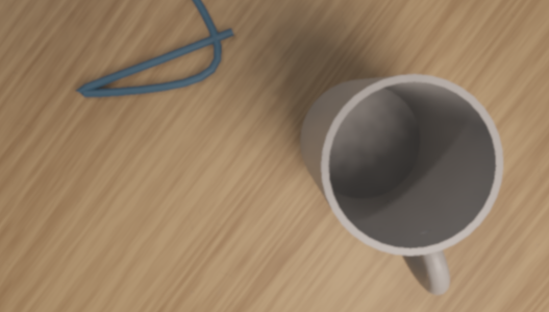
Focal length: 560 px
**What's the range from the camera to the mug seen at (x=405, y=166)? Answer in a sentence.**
The camera depth at the mug seen at (x=405, y=166) is 34.5cm.

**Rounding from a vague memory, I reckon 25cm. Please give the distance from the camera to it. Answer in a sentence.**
The camera sees the mug seen at (x=405, y=166) at a depth of 34.5cm.

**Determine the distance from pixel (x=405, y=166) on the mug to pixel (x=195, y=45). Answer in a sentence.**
A string stretched from pixel (x=405, y=166) on the mug to pixel (x=195, y=45) would measure 14.8cm.

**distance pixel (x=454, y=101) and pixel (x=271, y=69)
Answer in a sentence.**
The direct distance between pixel (x=454, y=101) and pixel (x=271, y=69) works out to 12.5cm.

